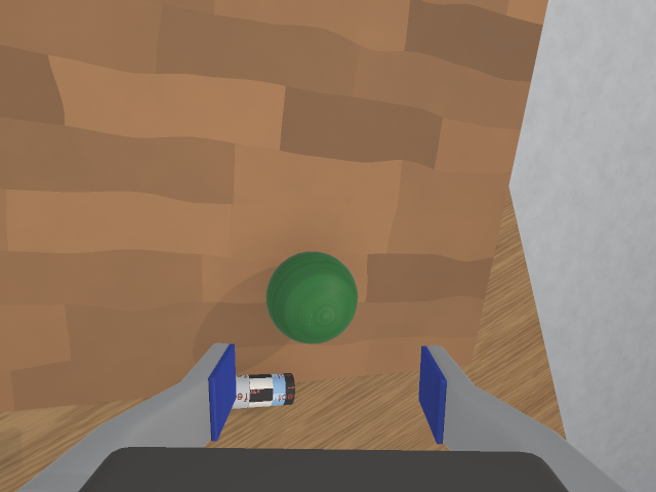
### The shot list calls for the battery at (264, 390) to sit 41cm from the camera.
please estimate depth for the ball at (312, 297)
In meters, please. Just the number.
0.201

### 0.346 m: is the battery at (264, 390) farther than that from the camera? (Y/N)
N.

